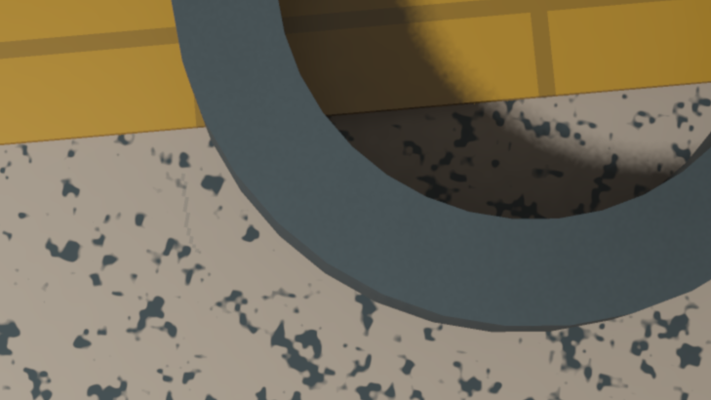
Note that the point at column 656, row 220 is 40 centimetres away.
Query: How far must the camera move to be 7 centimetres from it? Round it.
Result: 33 centimetres.
